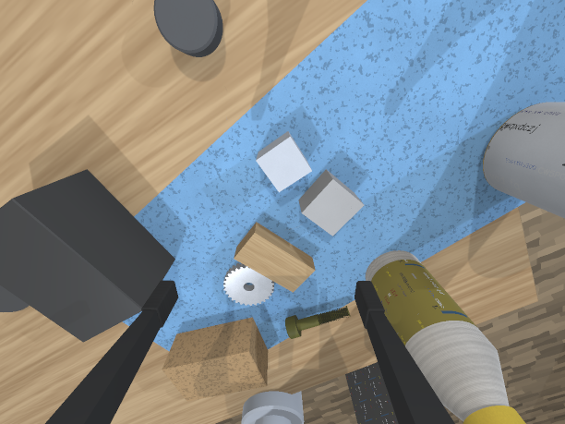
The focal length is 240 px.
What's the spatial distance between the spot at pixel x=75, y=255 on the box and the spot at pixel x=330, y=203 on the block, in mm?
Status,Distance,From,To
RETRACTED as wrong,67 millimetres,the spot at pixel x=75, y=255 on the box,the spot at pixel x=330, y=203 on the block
183 millimetres or so.
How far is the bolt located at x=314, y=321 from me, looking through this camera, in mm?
Looks like 267 millimetres.
